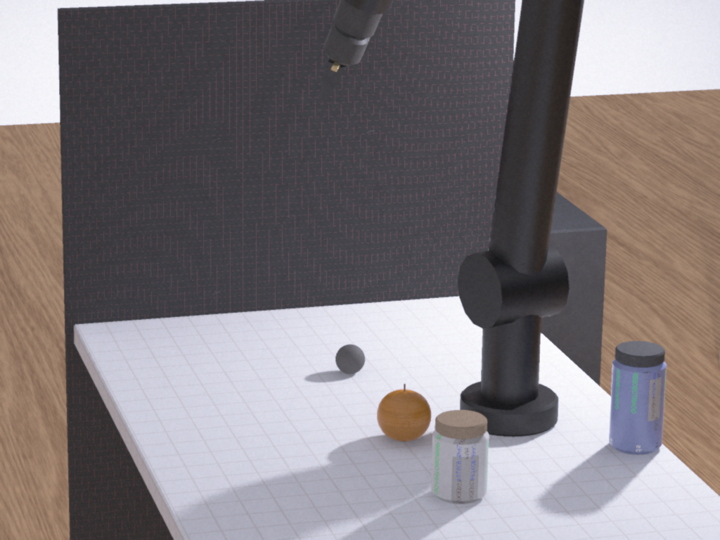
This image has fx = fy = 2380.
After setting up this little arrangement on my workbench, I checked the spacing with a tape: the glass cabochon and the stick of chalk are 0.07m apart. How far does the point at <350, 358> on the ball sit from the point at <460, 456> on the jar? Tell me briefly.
Just about 0.45m.
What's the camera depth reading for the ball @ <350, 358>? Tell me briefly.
The camera is 3.15m from the ball @ <350, 358>.
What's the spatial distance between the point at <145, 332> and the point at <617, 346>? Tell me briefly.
Around 0.75m.
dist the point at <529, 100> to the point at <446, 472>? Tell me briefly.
Roughly 0.45m.
